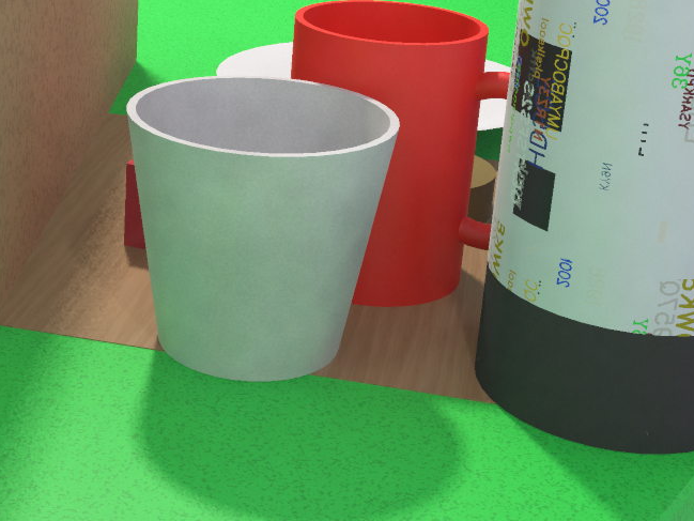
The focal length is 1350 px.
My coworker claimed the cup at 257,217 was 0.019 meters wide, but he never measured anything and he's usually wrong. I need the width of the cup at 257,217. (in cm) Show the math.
Distance ≈ 44.2 cm
Endpoints: (143, 228), (371, 228)
Apparent span = 371 − 143 = 228 px
Actual span = distance × apparent span ÷ focal length = 44.2 × 228 ÷ 1350 = 7.5 cm
